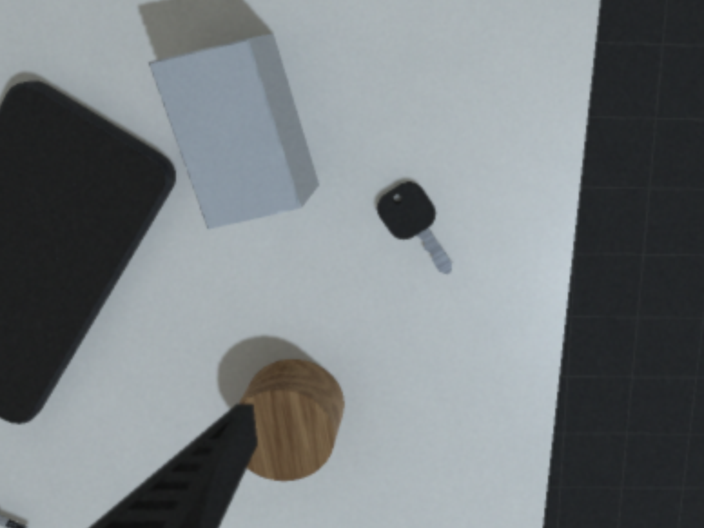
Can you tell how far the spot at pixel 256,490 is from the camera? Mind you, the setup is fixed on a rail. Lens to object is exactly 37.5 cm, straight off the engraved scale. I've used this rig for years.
37.5 cm
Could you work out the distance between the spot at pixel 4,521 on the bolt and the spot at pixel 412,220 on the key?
approx. 24.6 cm
